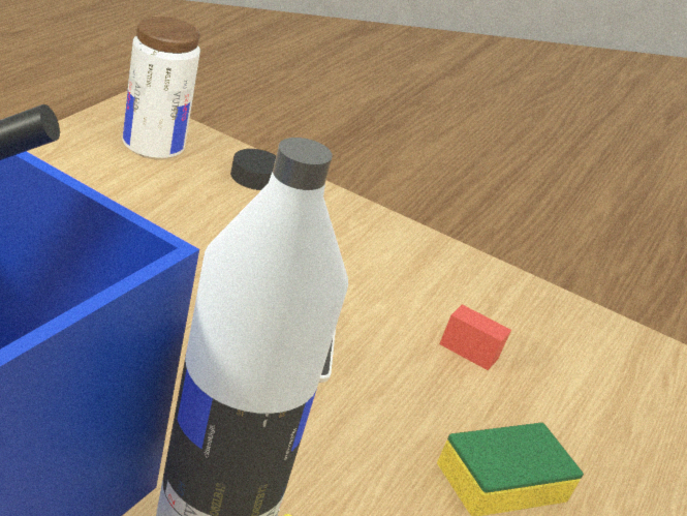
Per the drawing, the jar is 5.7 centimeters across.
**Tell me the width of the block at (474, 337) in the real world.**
4.4 centimeters

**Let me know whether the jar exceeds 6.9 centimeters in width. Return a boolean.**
False

